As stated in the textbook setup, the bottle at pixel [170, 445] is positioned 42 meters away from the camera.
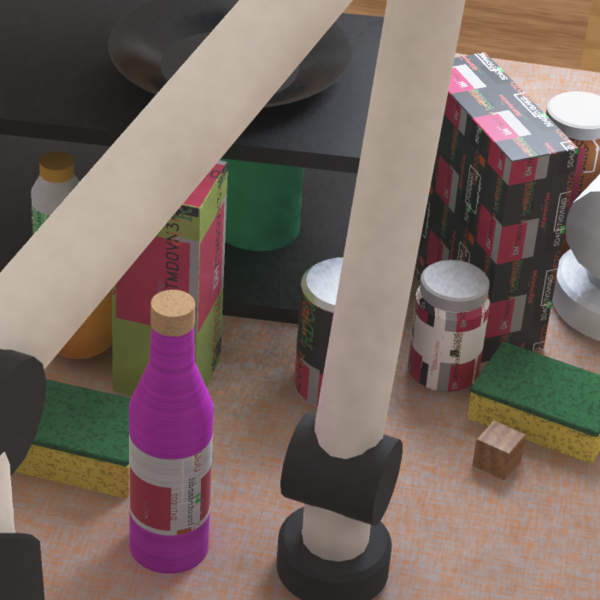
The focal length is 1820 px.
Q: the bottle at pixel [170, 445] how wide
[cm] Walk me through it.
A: 42 meters can't be right, so I'll go by the picture.
Depth ≈ 128.2 cm
Endpoints: (129, 431), (212, 431)
Size in pixels = 212 - 129 = 83 px
Actual size = depth × size in pixels / focal length = 128.2 × 83 / 1820 = 5.8 cm
